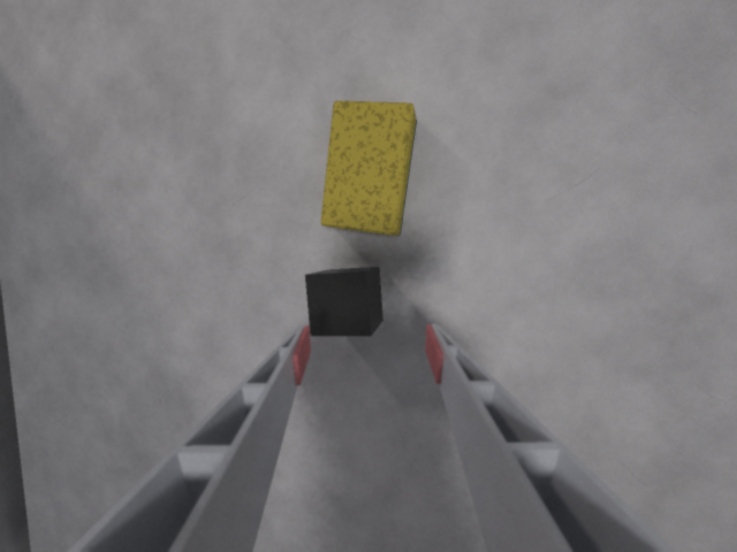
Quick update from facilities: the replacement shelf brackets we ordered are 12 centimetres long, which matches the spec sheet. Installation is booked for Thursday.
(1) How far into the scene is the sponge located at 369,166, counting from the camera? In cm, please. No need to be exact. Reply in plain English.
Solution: I'd say 23 centimetres.
